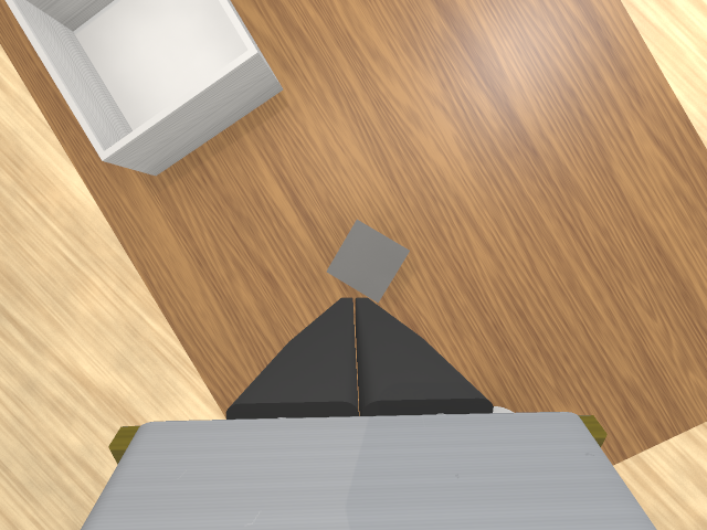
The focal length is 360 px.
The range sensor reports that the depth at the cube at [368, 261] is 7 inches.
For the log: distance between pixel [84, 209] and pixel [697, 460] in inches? 15.5 inches.
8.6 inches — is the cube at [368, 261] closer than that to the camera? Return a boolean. True
